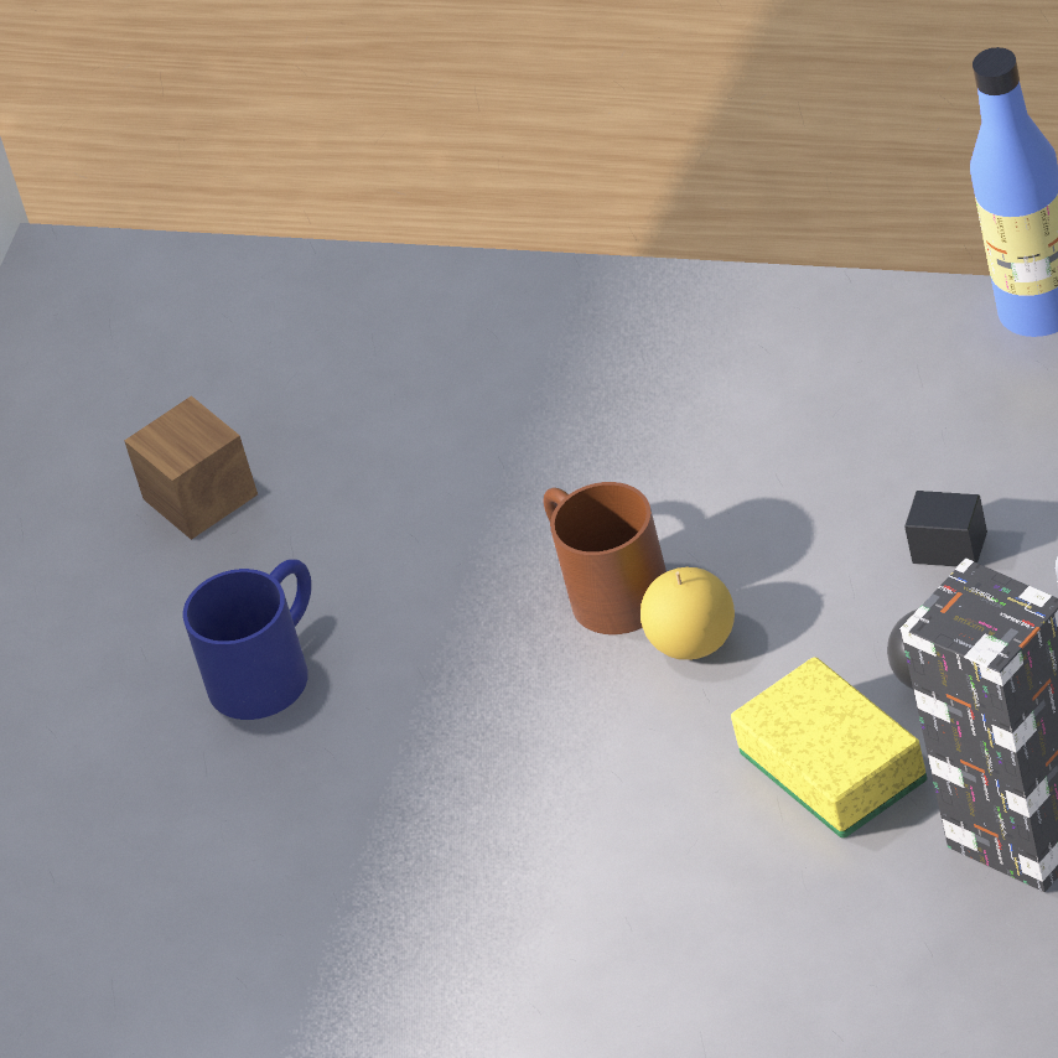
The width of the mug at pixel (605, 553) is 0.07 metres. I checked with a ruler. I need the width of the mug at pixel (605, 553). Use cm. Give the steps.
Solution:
True span ~ 7.0 cm, as given
Answer: 7.0 cm
